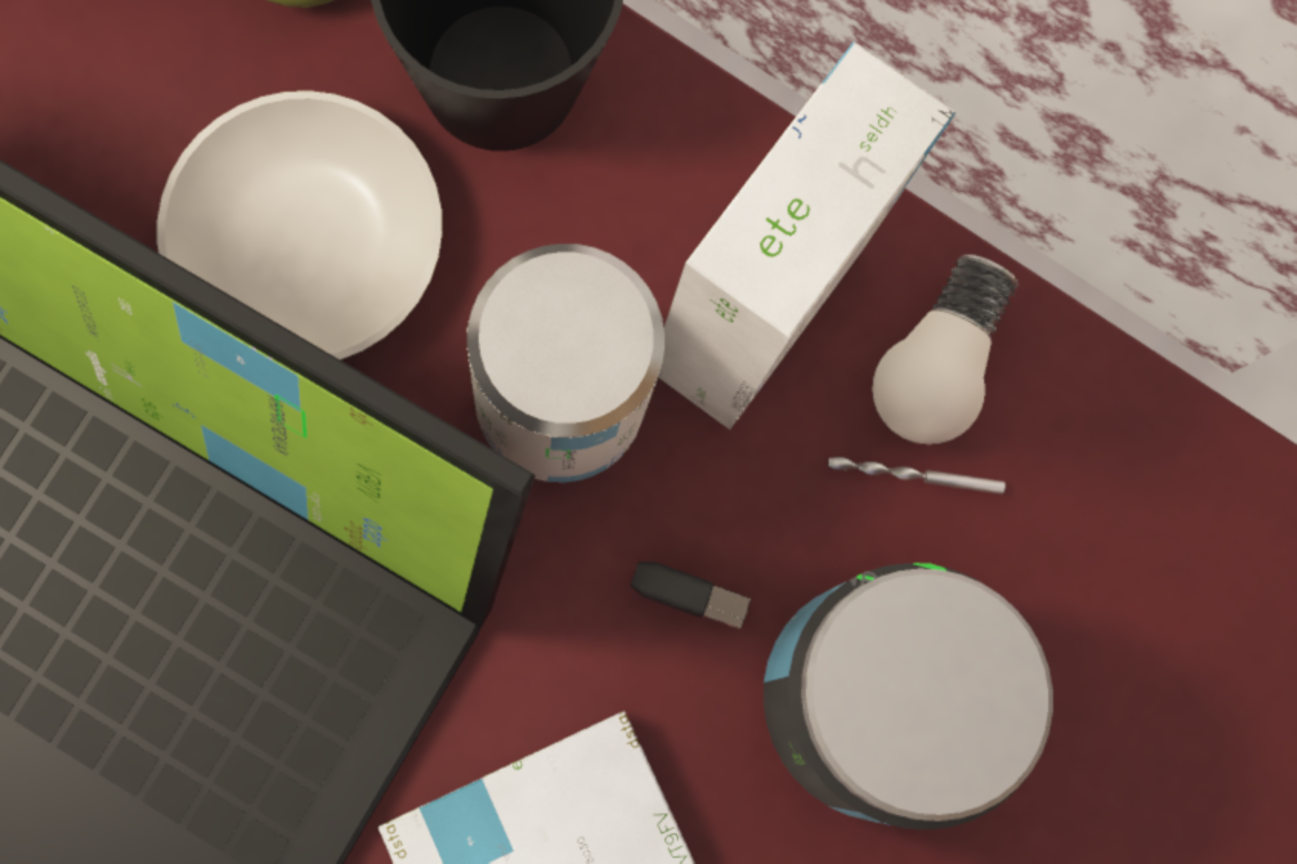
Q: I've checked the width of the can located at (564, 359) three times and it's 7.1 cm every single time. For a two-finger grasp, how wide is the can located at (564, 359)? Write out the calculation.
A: Real size = 7.1 cm (from the question)
Answer: 7.1 cm
